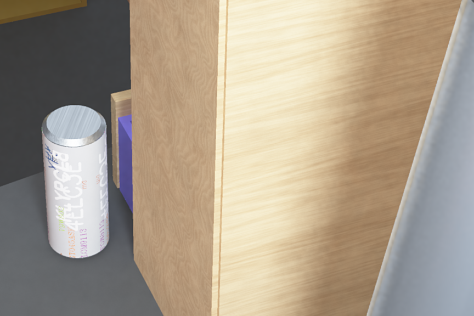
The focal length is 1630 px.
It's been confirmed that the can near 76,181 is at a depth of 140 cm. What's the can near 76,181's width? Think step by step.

Depth ≈ 140.0 cm (as stated)
Edges: (45, 182), (107, 181)
Size in the image = √((107 - 45)² + (182 - 181)²) = 62 px
True size = depth × size in the image / focal length = 140.0 × 62 / 1630 = 5.3 cm
